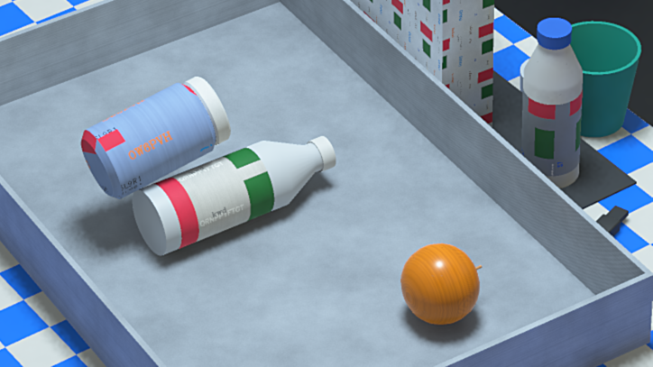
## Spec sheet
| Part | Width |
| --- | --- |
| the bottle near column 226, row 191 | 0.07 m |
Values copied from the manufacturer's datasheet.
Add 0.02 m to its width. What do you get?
Going by the figure you gave, it's 0.09 m.
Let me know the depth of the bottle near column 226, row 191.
That's 3.02 m.
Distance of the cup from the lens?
3.11 m from the camera.
